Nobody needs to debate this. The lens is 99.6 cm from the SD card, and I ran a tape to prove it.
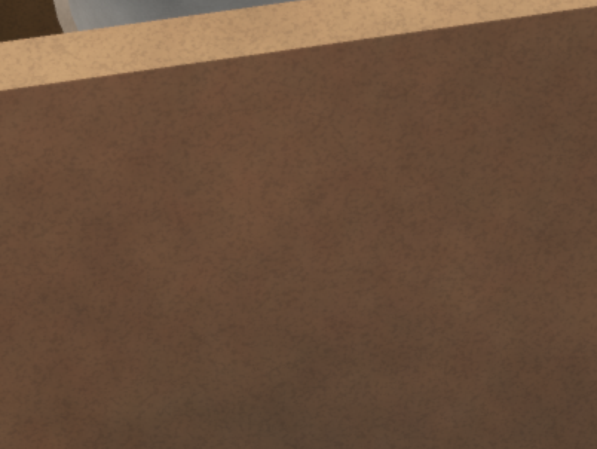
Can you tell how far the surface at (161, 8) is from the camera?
86.5 cm
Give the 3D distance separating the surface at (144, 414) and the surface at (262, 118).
8.6 cm
